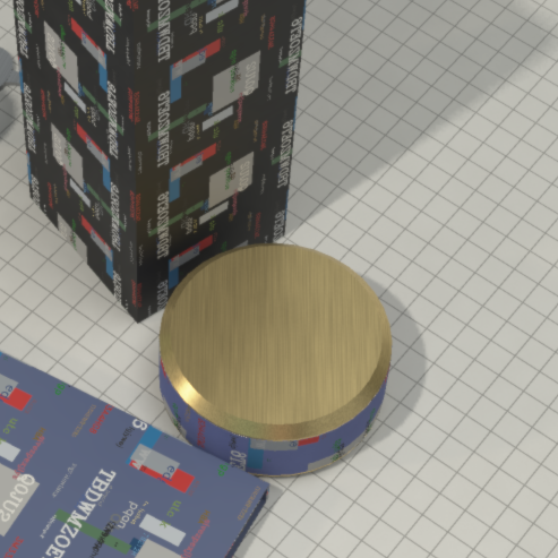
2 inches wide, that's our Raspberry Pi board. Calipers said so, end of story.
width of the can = 3.3 inches
